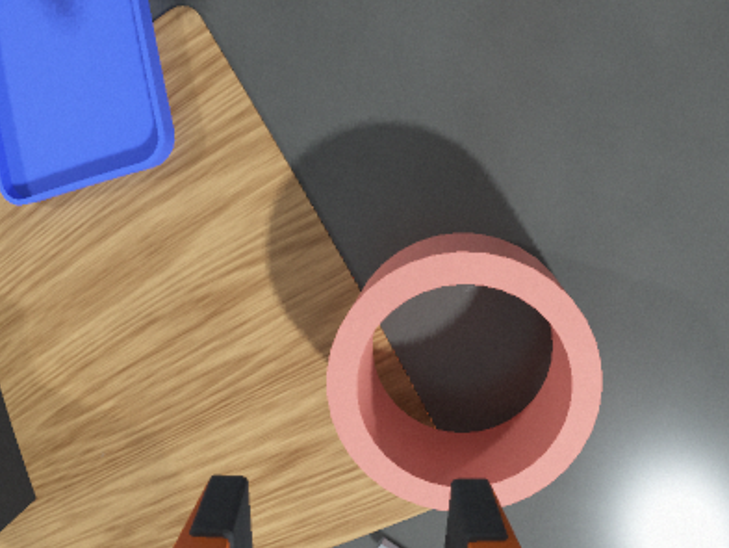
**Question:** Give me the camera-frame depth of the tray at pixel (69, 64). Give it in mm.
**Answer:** 260 millimetres

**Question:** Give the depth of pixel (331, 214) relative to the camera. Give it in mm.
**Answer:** 264 millimetres

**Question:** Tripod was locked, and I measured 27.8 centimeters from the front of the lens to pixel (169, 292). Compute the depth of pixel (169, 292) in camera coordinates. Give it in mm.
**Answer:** 278 millimetres

